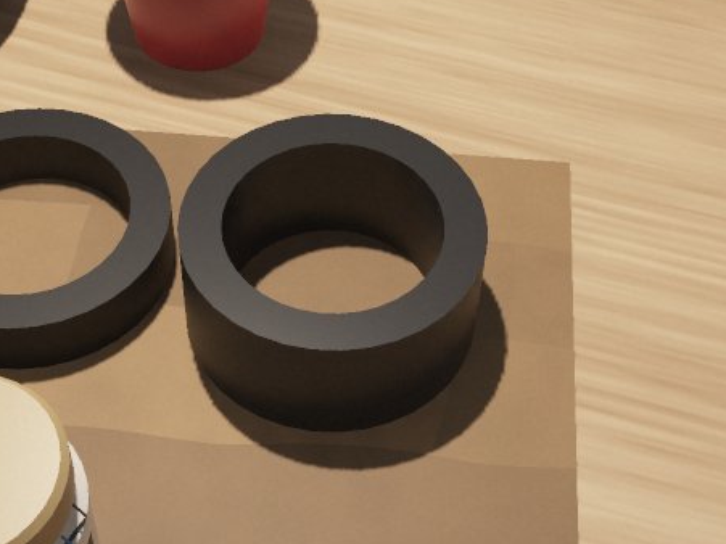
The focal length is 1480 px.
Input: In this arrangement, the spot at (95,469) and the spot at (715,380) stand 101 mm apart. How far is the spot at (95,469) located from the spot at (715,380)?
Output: Straight line: 101 mm.
